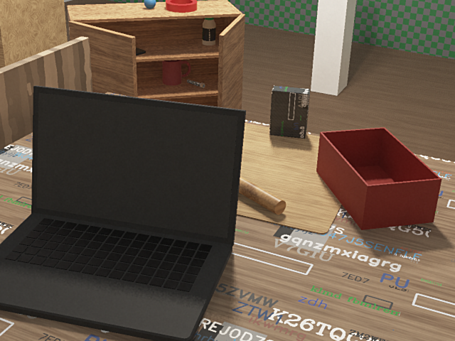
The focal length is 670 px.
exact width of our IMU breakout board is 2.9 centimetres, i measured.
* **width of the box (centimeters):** 7.2
